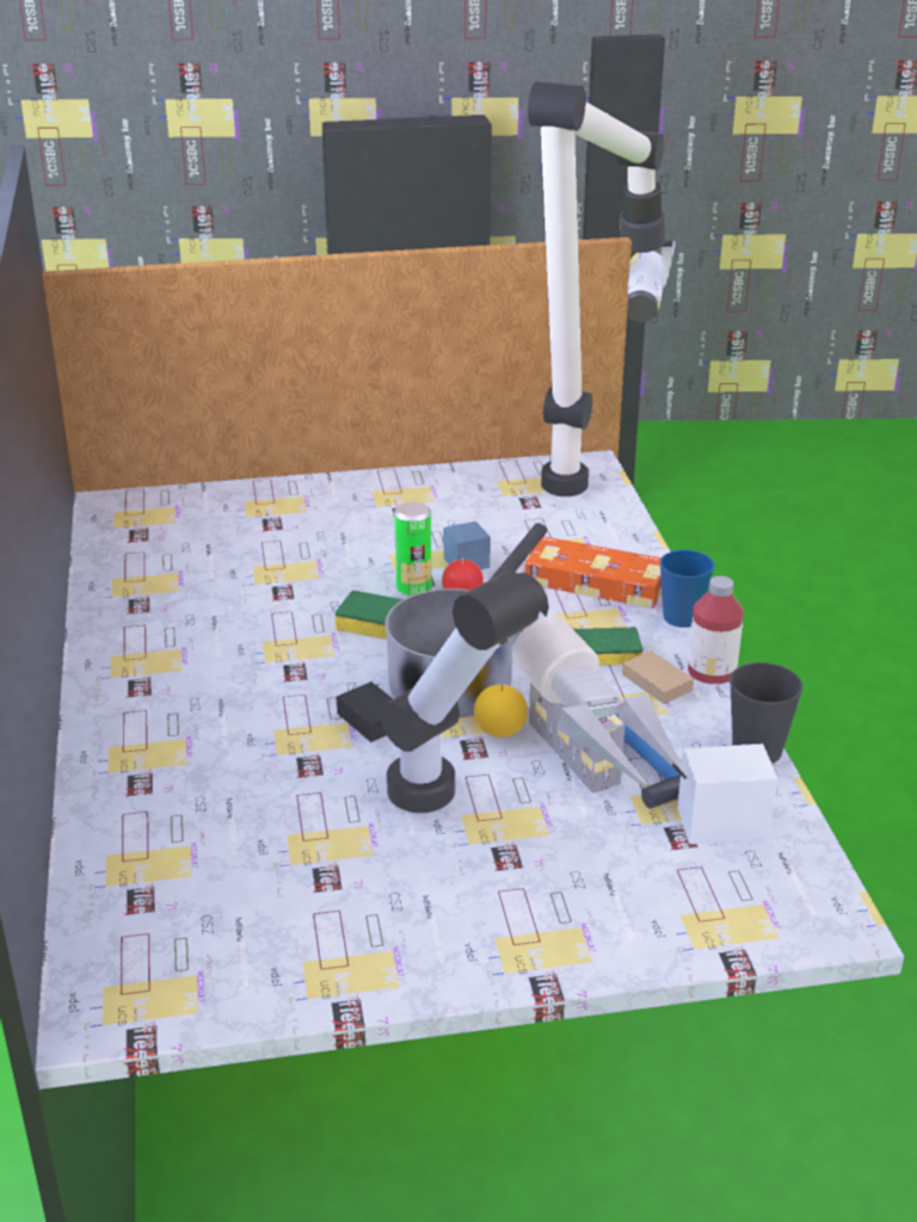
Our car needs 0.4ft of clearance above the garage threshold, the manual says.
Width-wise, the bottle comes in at 0.2ft.
